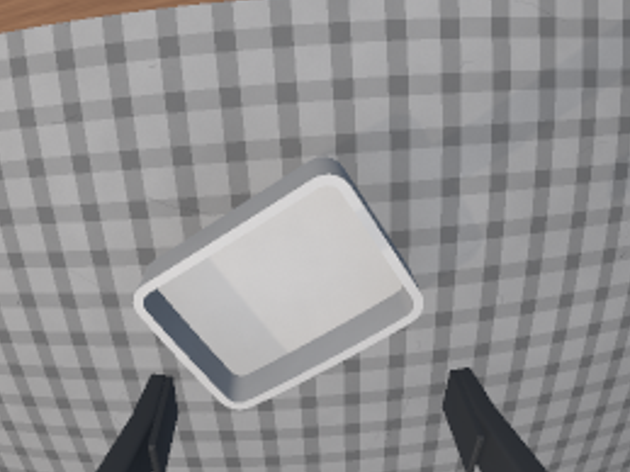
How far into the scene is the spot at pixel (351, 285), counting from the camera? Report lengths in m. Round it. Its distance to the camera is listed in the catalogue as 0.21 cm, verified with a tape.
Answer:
0.21 cm can't be right. It looks like about 0.21 m.
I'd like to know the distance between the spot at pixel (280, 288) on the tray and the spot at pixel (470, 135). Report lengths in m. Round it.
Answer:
About 0.09 m
